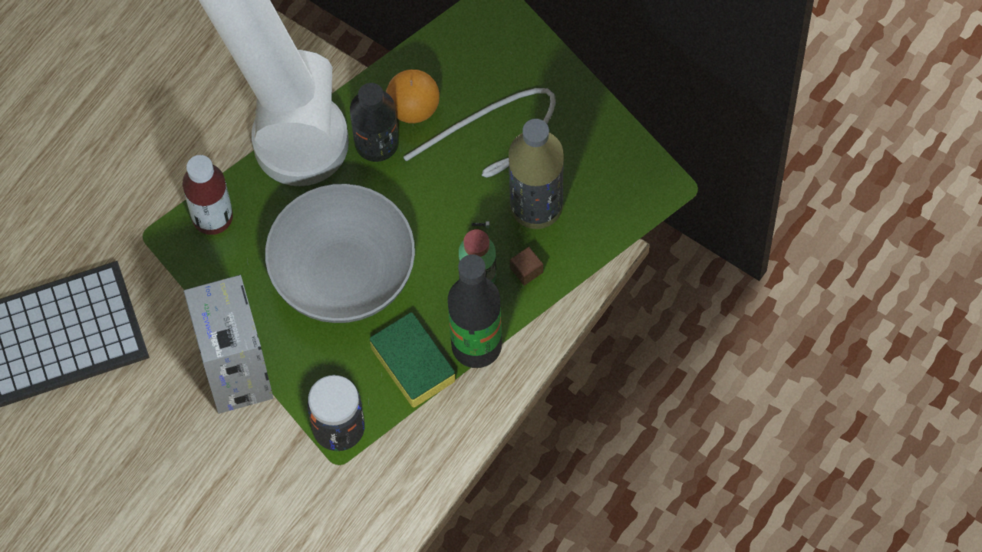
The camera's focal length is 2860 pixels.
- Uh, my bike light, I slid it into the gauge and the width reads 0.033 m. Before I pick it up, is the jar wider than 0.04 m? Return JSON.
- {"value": true}
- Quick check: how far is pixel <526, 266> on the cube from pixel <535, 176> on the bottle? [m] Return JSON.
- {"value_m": 0.13}
